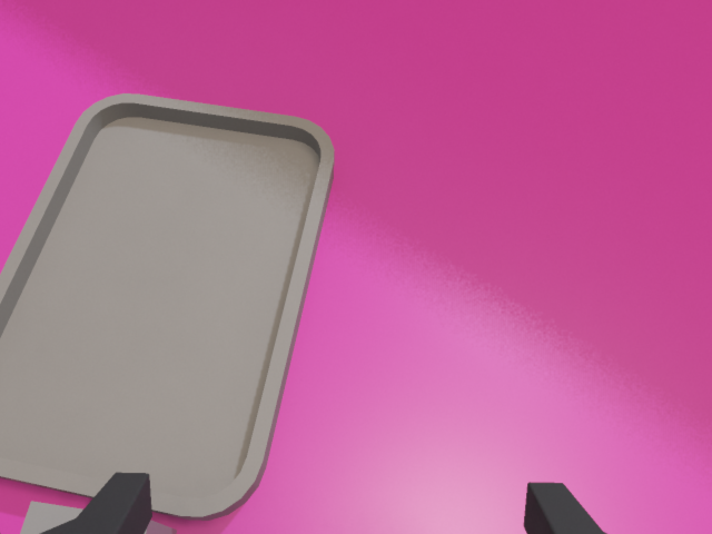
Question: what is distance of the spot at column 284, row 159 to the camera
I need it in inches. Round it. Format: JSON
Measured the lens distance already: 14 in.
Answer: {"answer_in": 14}

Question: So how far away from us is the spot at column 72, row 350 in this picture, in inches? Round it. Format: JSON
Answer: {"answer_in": 12}

